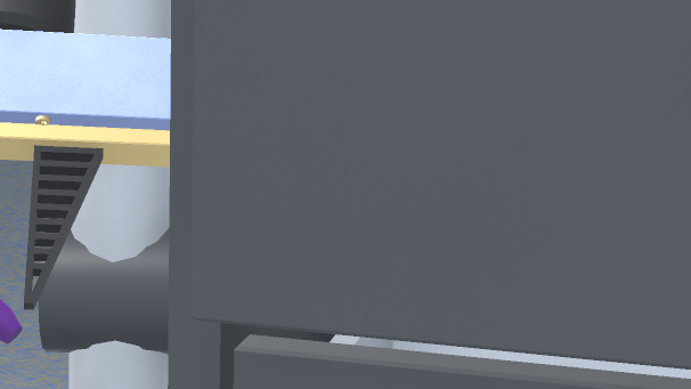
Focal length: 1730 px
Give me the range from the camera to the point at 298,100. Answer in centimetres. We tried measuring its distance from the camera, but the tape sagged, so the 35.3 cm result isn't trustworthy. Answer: 39.2 cm
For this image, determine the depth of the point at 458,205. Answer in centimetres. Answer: 38.9 cm
